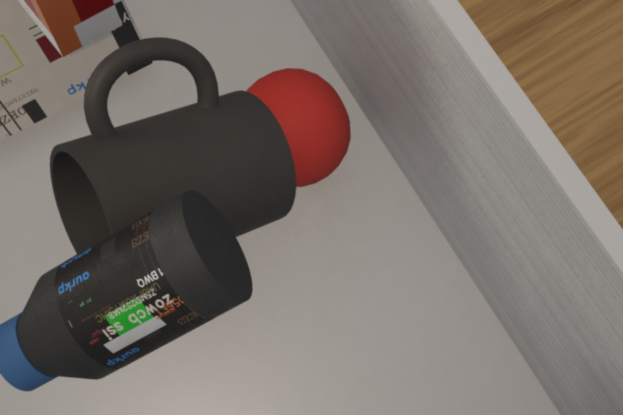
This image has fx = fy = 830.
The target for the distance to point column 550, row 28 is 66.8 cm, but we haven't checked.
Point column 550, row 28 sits 50.1 cm from the camera.
